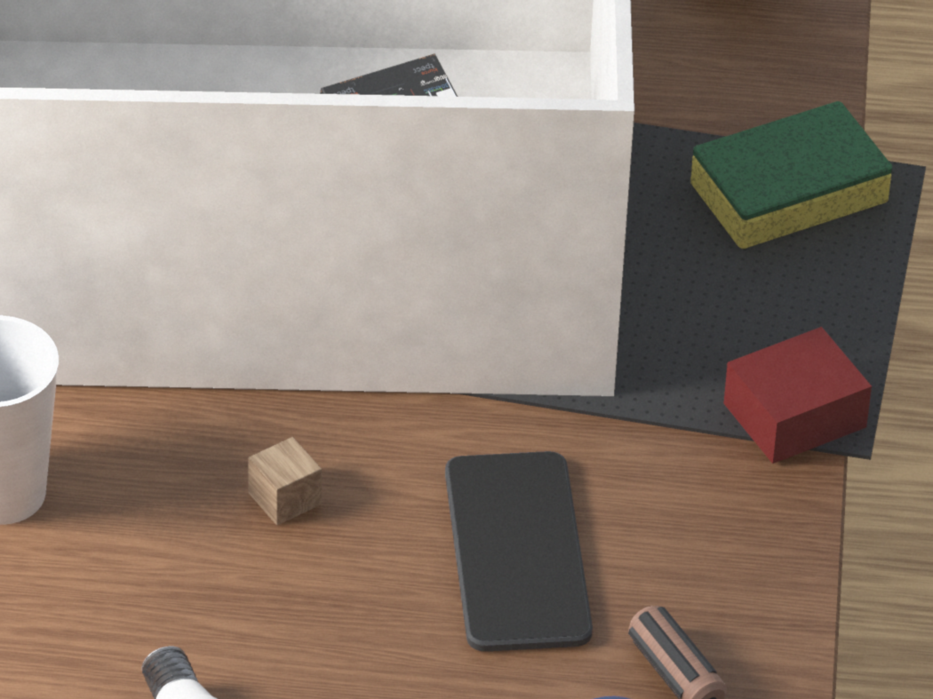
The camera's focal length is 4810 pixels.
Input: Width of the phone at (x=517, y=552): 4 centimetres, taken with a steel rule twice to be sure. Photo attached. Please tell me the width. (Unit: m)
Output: 0.04 m.
